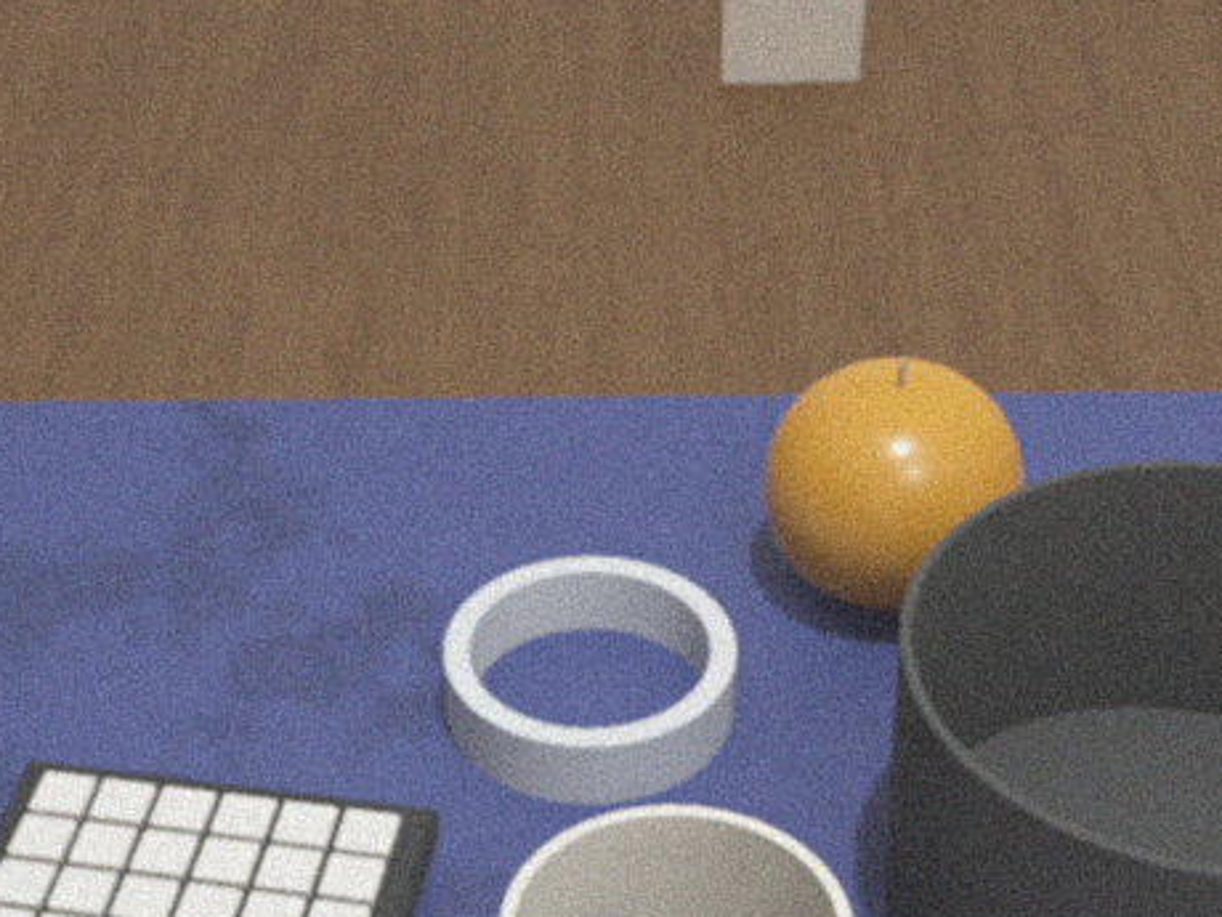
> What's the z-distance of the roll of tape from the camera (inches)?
approx. 30.1 inches
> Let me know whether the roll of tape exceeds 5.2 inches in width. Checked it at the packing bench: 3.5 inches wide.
no
